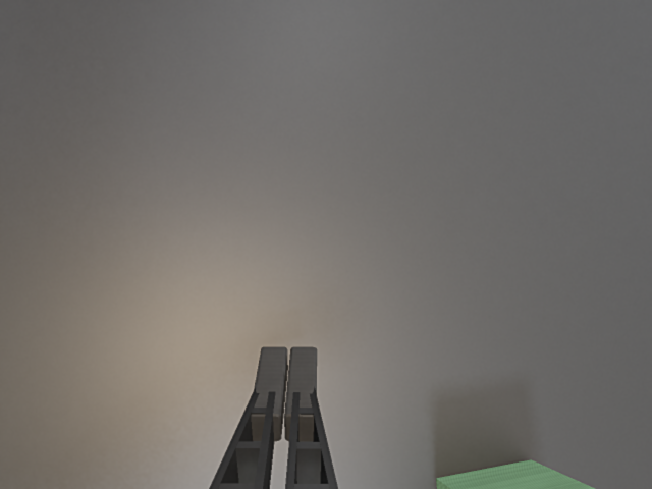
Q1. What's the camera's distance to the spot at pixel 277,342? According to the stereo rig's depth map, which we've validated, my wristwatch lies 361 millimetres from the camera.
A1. Approx. 178 millimetres.

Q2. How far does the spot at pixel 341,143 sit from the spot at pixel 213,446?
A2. Approx. 122 millimetres.

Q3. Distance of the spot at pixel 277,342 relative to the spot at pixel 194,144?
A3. Approx. 79 millimetres.

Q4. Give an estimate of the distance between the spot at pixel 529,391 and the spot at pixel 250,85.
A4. Approx. 168 millimetres.

